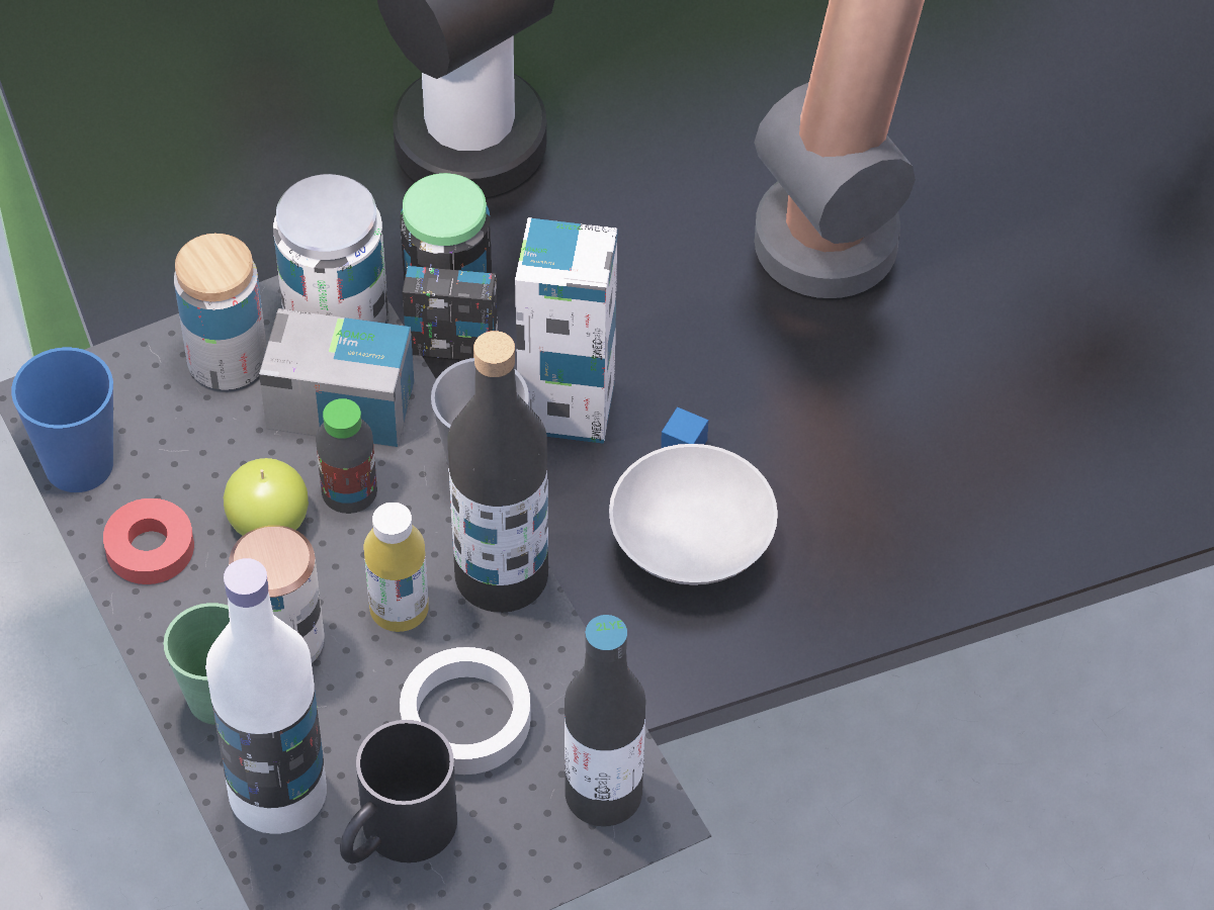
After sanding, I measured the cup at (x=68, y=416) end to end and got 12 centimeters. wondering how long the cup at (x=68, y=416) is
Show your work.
Real span ≈ 12.0 cm (as stated)
Answer: 12.0 cm
